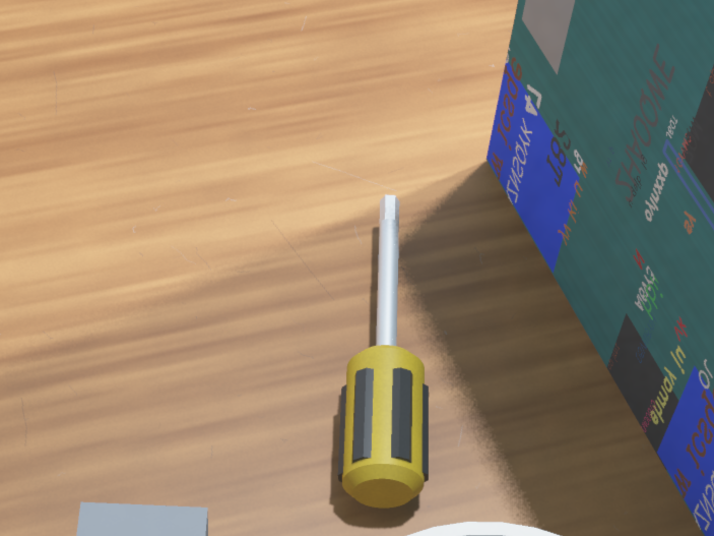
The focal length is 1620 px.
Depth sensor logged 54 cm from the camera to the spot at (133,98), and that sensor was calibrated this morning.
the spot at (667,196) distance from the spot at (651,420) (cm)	7.8
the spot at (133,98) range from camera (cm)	54
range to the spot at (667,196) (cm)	42.1
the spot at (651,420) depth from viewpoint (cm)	46.7
